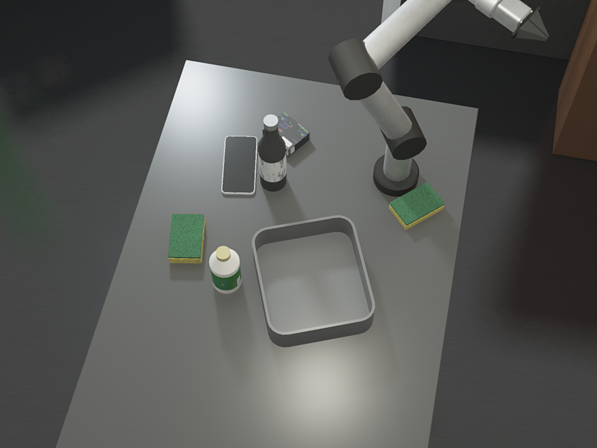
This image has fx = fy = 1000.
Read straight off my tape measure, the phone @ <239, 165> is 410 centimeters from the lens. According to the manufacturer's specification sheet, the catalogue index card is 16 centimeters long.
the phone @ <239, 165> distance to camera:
410 centimeters
